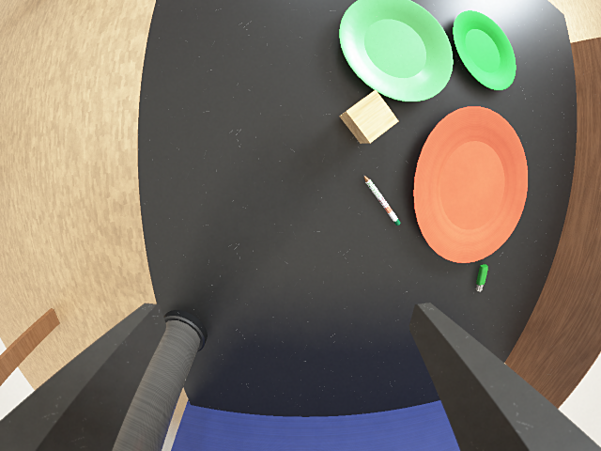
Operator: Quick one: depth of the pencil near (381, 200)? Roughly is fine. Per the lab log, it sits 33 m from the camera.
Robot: Roughly 33 cm. The 33 m figure must have the wrong number or unit.
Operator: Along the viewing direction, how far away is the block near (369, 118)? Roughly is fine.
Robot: 26 cm
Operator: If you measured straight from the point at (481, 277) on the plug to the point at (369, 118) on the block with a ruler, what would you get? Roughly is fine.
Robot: 35 cm
